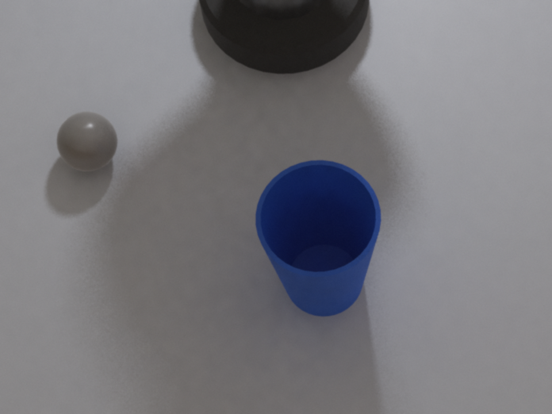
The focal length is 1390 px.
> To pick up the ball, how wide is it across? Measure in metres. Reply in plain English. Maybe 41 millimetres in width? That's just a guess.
0.039m, roughly.
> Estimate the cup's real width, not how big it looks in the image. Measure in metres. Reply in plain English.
About 0.071m across.
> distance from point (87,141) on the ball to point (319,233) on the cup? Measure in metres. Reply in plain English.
Looks like 0.163m.
